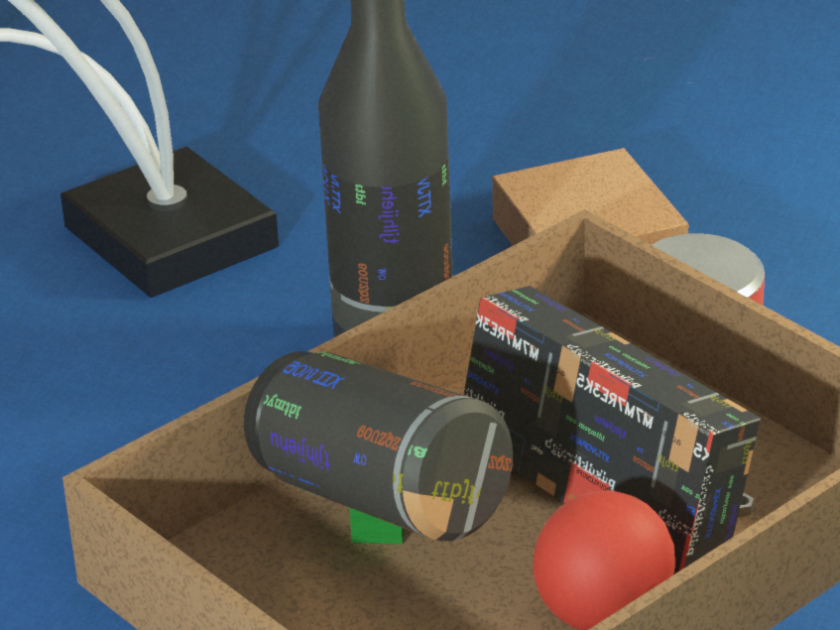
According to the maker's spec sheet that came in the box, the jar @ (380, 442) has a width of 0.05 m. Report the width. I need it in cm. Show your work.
Physical span ≈ 5.0 cm, as given
So the width is 5.0 cm.
